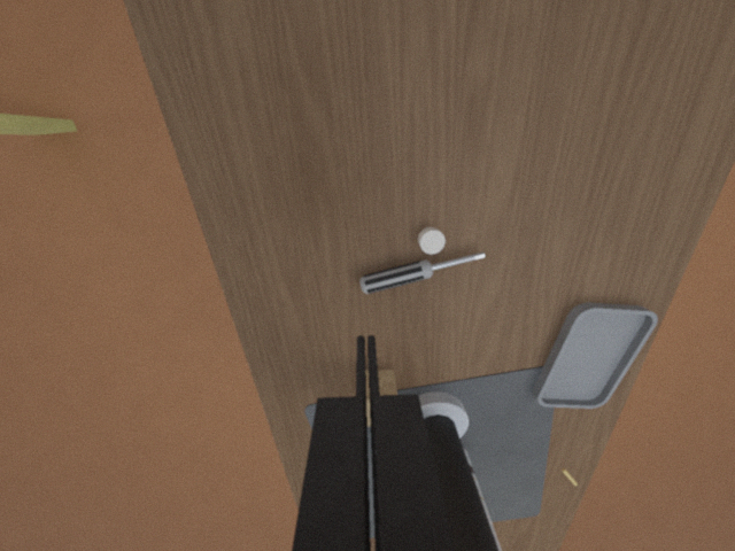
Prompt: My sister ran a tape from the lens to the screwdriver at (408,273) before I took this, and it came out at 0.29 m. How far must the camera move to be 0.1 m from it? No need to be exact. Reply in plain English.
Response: It works out to 0.19 m.

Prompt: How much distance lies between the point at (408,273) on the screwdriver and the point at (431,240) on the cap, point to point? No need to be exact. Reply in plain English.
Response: Straight line: 0.04 m.

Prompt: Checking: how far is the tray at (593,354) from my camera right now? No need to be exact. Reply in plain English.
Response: Depth: 0.36 m.

